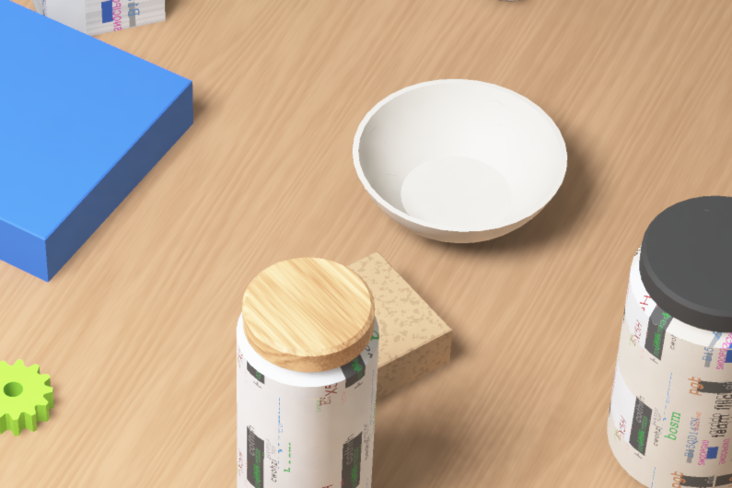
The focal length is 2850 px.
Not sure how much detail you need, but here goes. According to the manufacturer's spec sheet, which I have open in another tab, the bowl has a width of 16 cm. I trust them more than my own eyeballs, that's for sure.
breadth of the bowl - 16 cm.
